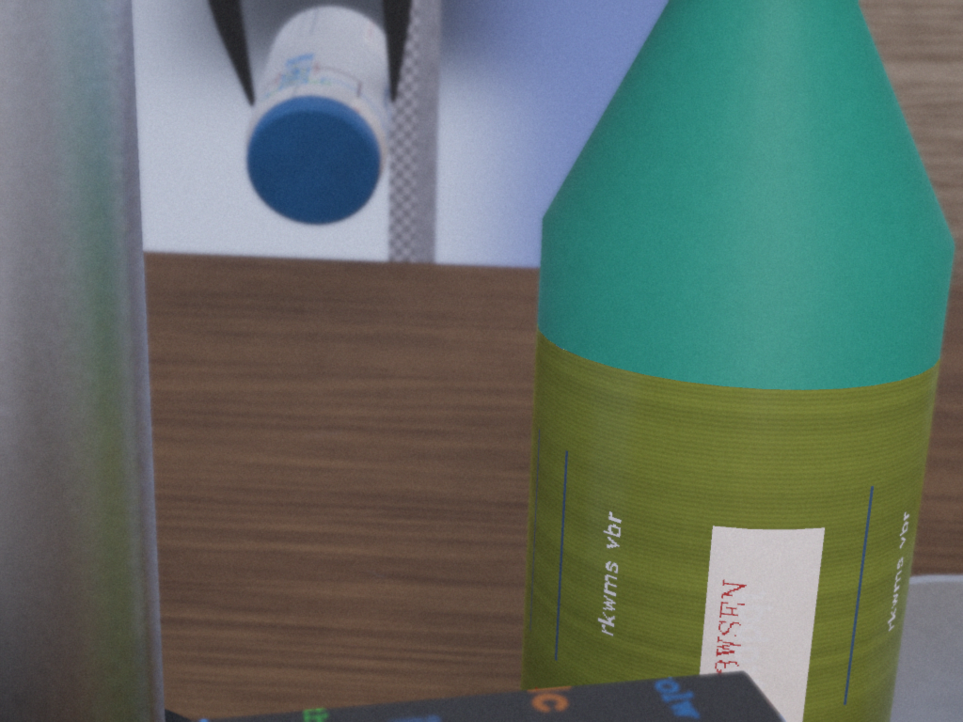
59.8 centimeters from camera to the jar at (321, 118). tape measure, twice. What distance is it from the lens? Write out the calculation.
Distance: about 59.8 cm (from the question)
So the depth is 59.8 cm.
